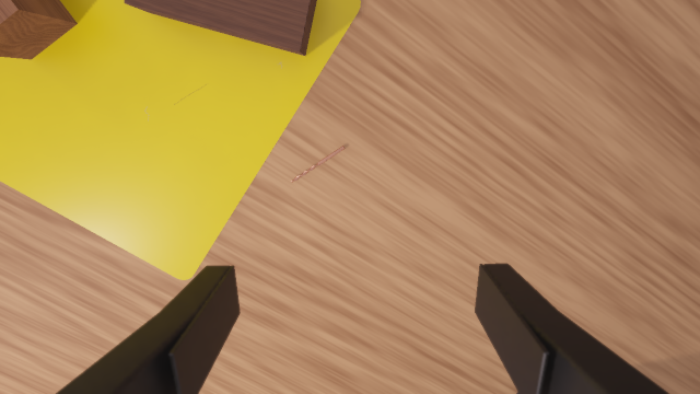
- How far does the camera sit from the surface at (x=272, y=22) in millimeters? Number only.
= 221
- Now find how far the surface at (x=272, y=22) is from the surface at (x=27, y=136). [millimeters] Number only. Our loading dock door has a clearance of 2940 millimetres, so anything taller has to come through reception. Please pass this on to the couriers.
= 222
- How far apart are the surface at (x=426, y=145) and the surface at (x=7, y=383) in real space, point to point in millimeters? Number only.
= 474
